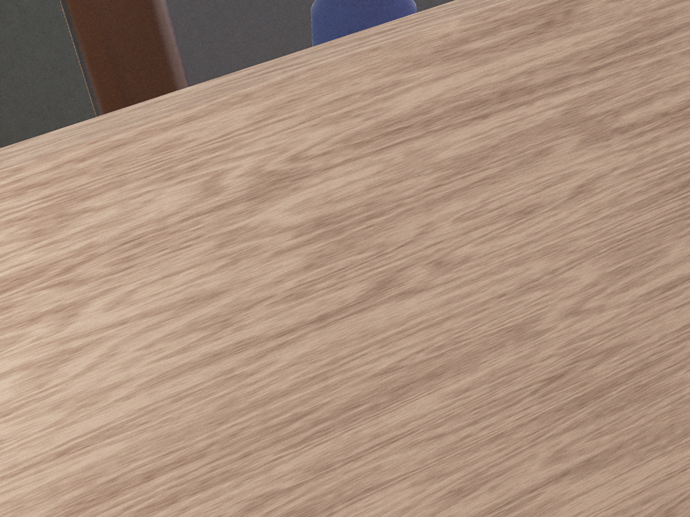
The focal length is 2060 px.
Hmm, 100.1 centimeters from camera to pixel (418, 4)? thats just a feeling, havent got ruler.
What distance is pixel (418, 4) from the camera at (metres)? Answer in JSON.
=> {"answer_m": 2.891}
